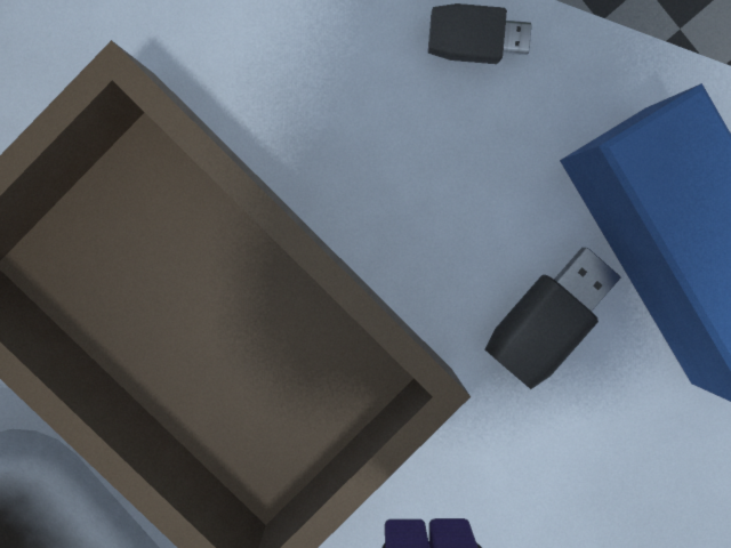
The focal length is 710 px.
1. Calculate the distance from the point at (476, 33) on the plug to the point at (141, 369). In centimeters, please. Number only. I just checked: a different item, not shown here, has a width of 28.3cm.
12.3
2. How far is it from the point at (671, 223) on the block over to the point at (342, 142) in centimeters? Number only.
8.3
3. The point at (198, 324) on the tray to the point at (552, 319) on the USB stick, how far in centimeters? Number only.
9.2
